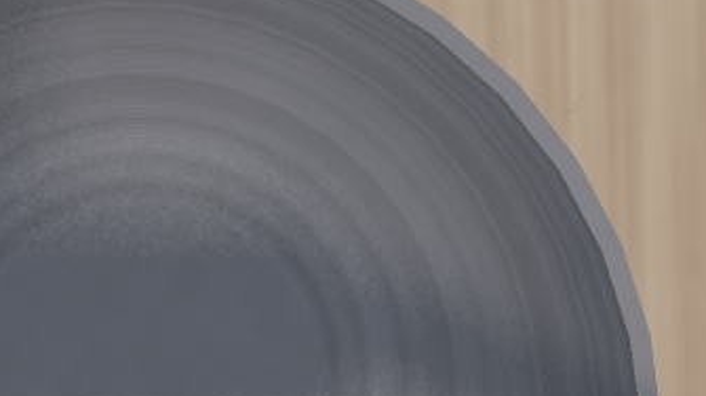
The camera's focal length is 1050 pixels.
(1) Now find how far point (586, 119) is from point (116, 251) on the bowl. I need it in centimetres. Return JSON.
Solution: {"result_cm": 9.1}
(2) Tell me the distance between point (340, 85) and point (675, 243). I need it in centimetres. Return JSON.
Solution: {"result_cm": 7.4}
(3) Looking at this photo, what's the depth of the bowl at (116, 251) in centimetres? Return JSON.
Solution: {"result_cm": 19.3}
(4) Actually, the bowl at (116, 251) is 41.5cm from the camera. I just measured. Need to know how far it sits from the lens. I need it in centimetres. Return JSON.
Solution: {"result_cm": 41.5}
